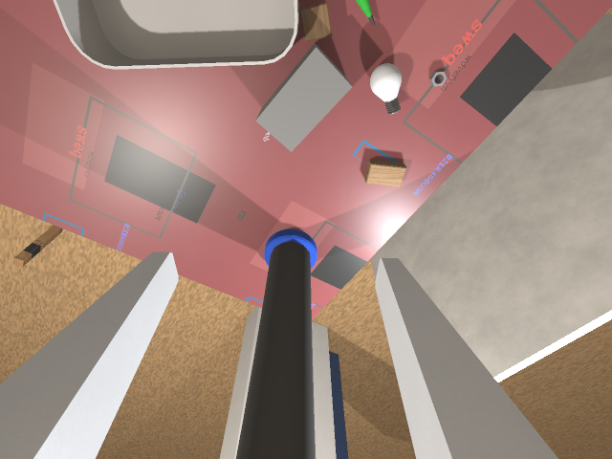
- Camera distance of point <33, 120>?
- Around 41.5 cm.
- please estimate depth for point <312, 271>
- Around 56.7 cm.
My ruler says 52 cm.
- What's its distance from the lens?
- 52 cm.
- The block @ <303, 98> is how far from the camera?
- Around 31.2 cm.
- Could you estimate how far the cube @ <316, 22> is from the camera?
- Around 30 cm.
